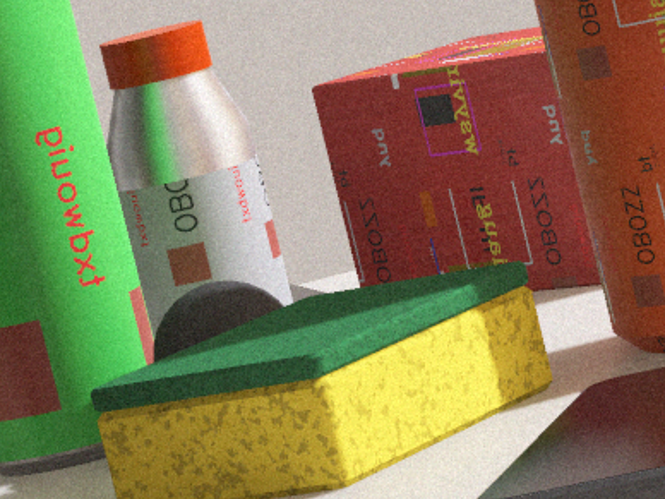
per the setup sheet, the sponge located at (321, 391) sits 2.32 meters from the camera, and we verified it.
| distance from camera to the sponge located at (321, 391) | 2.32 meters |
